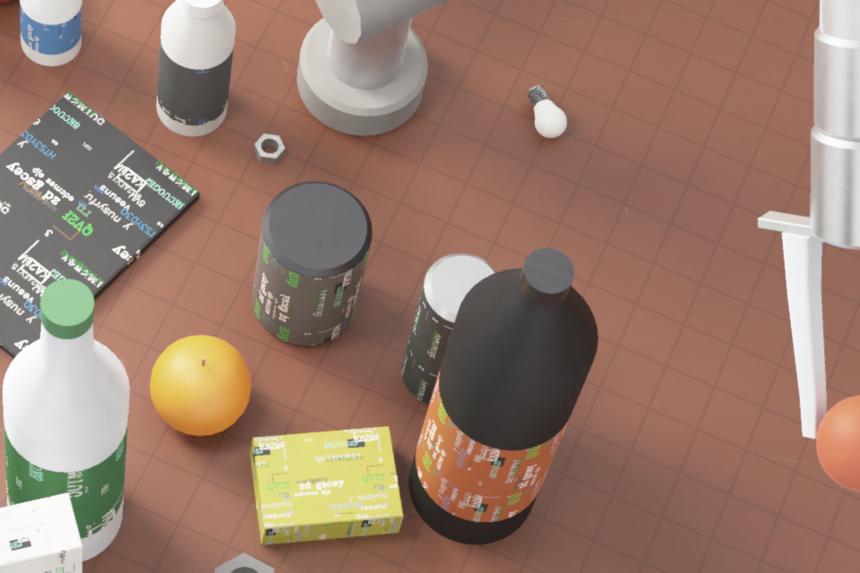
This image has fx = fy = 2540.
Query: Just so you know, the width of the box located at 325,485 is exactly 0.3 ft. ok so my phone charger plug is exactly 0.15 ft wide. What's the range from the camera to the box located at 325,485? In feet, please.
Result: 5.3 ft from the camera.
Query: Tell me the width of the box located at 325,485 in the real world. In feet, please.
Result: 0.3 ft
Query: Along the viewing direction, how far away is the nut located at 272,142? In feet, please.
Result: It's 5.8 ft away.
